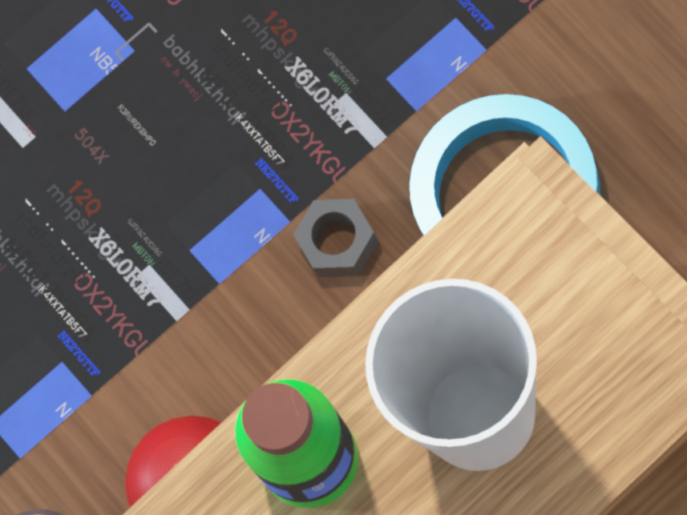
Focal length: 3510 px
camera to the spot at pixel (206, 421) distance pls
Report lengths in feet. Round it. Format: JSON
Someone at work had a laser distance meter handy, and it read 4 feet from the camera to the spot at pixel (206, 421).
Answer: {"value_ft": 4}
